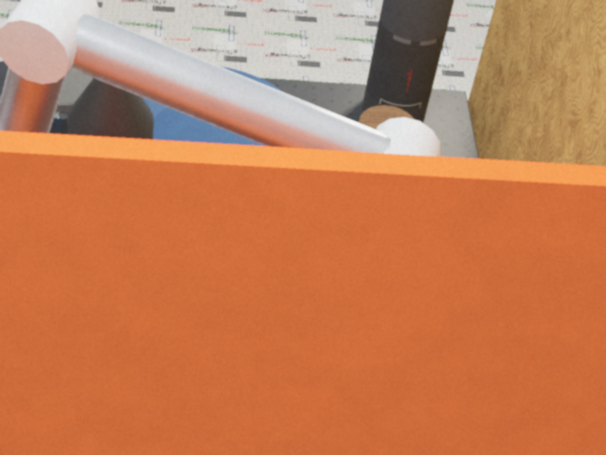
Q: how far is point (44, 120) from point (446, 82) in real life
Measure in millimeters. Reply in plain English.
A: In the real scene, point (446, 82) and point (44, 120) are separated by 1749 mm, point to point.
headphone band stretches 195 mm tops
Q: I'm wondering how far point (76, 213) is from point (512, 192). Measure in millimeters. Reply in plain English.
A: The direct distance between point (512, 192) and point (76, 213) works out to 301 mm.
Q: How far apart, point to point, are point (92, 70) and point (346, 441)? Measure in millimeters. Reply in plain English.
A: The distance from point (92, 70) to point (346, 441) is 381 mm.
